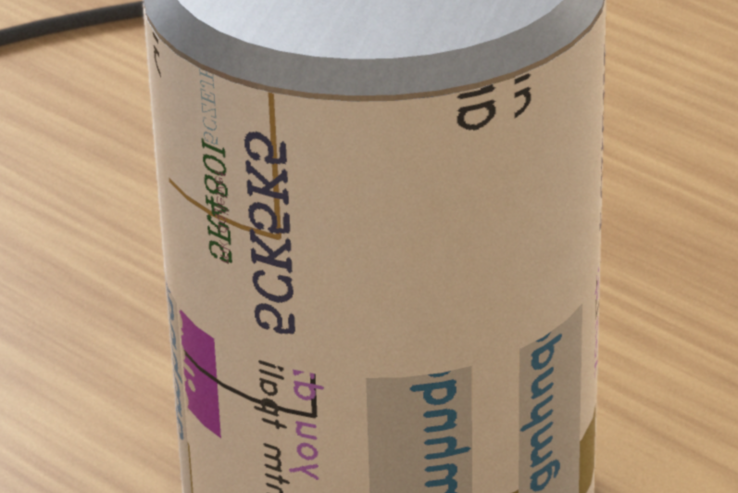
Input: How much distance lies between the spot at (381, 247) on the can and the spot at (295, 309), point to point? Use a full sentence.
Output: The segment joining the spot at (381, 247) on the can and the spot at (295, 309) has a length of 1.9 cm.
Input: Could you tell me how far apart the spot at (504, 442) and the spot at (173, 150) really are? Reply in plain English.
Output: Straight-line distance, the spot at (504, 442) to the spot at (173, 150): 7.3 cm.
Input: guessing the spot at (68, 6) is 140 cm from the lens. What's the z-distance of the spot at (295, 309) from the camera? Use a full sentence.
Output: The distance between the lens and the spot at (295, 309) is 42.9 cm.
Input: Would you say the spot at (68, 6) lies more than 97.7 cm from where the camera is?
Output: No
